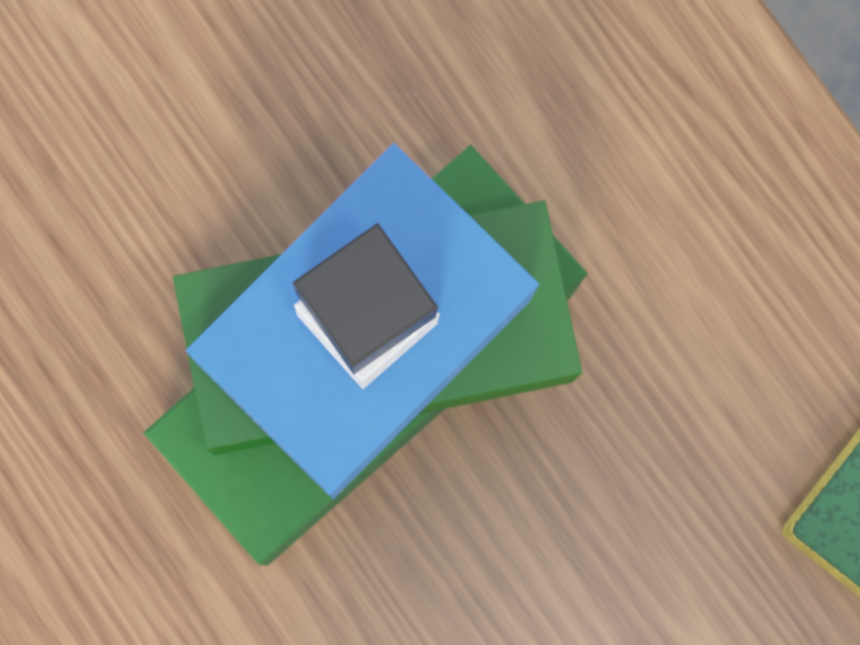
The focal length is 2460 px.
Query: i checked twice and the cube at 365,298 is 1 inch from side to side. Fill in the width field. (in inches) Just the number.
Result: 1
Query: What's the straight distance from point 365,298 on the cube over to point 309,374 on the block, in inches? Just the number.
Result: 2.1
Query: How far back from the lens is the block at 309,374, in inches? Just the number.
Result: 24.8
